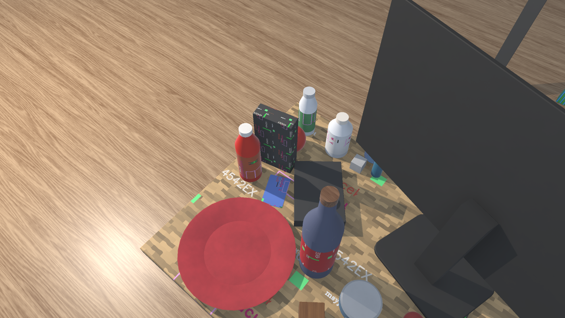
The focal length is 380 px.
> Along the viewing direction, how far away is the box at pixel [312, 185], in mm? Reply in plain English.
Close to 928 mm.
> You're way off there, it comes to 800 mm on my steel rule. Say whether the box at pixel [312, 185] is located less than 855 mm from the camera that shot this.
yes
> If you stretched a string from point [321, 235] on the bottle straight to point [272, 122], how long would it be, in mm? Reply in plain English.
It comes to 257 mm.
